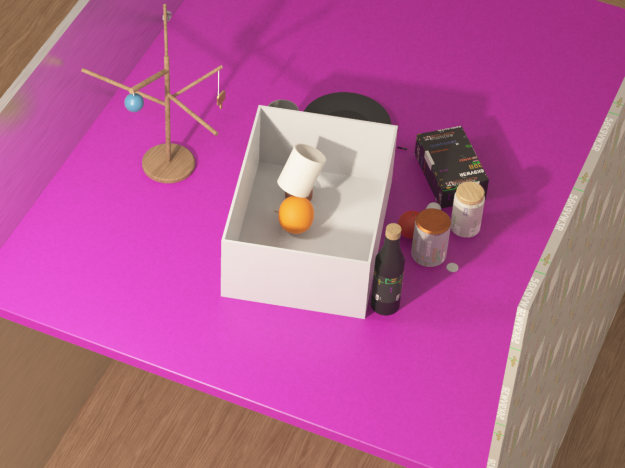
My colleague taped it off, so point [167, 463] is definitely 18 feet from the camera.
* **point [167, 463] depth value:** 18 feet
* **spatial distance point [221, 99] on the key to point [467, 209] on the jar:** 2 feet
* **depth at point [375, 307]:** 15 feet
